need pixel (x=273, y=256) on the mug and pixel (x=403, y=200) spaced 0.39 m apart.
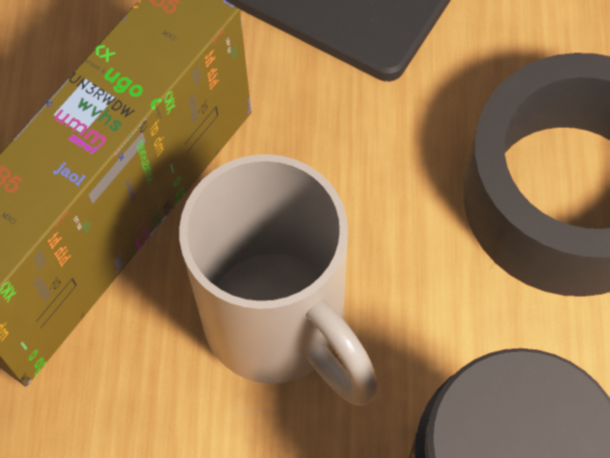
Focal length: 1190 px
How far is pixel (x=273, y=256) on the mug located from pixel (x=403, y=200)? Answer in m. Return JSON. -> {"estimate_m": 0.07}
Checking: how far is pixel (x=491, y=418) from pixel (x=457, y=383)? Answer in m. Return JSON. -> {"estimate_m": 0.017}
